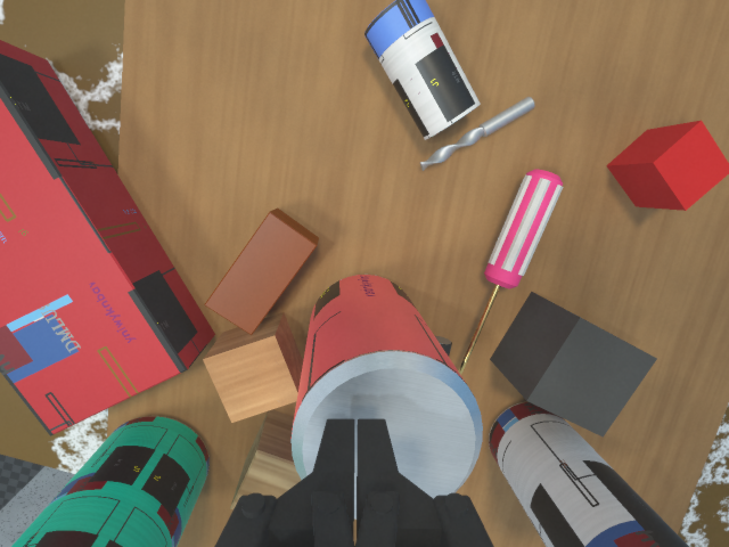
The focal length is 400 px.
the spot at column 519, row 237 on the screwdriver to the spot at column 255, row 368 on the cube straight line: 16.1 cm.
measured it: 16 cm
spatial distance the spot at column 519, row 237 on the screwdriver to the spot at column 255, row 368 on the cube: 16 cm.
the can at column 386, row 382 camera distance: 12.7 cm.
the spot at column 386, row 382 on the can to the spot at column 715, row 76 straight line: 26.9 cm.
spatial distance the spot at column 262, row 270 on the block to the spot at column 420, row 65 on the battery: 12.6 cm.
